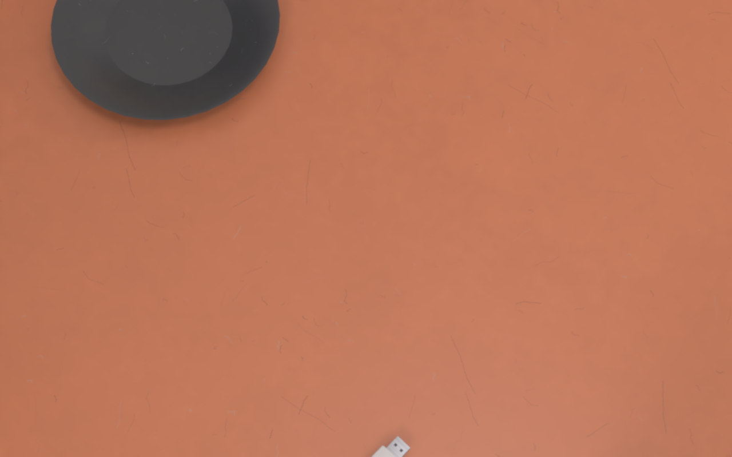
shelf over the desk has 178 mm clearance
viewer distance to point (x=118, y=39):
837 mm
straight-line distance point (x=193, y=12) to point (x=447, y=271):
297 mm
